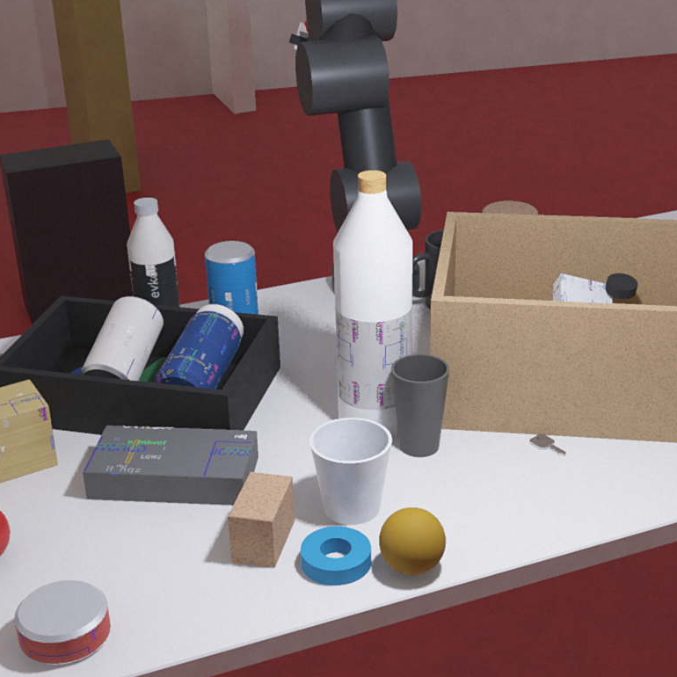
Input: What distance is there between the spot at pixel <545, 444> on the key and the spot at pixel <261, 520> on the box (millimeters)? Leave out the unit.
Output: 379
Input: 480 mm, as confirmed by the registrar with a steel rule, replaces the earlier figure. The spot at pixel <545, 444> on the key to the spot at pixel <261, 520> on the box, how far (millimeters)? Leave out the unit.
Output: 480
